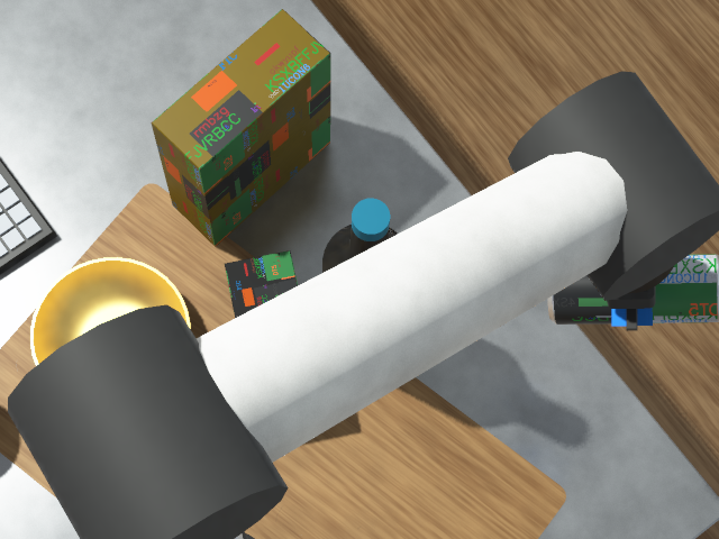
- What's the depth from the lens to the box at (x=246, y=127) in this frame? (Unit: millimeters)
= 1343
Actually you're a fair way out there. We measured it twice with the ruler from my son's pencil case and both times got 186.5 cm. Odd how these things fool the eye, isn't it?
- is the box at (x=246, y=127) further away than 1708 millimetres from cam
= yes
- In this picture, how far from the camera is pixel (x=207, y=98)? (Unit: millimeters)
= 1875
